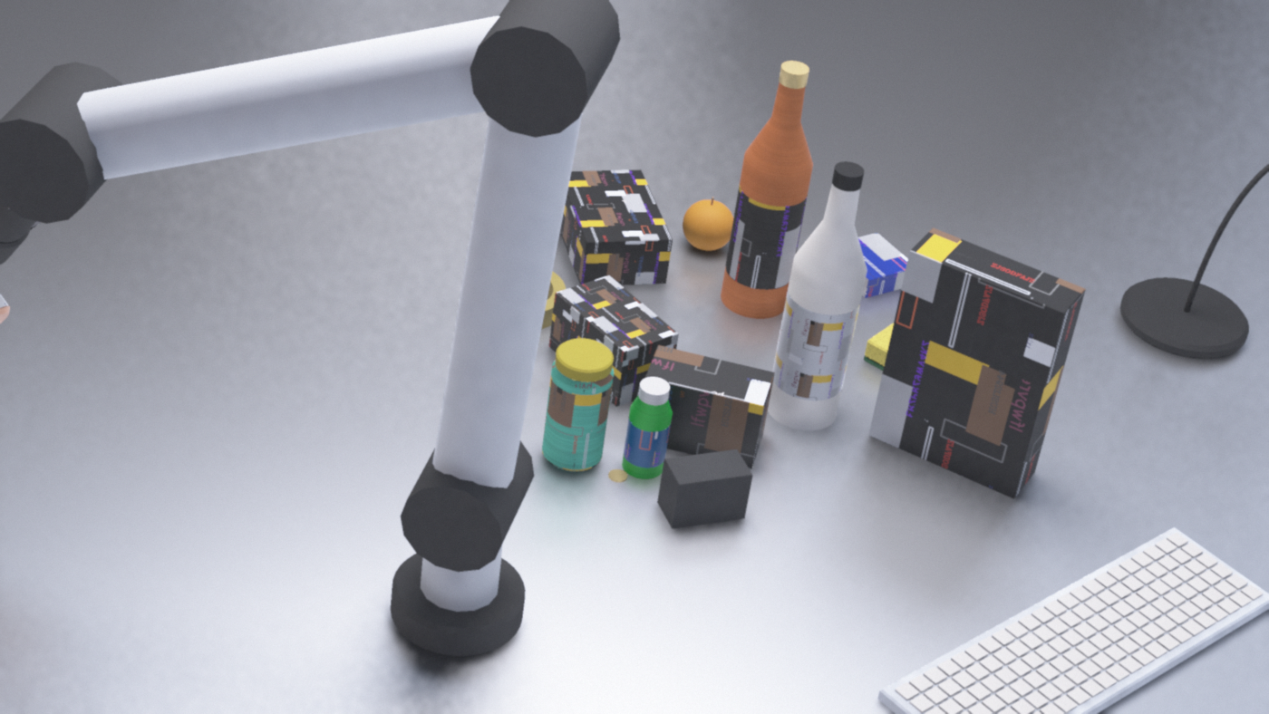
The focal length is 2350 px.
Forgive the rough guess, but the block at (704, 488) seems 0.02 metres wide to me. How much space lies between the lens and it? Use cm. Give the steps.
Actual size ≈ 9.3 cm
Endpoints: (658, 495), (750, 482)
Size in pixels = √((750 − 658)² + (495 − 482)²) = 93 px
Depth = focal length × actual size ÷ size in pixels = 2350 × 9.3 ÷ 93 = 235.0 cm
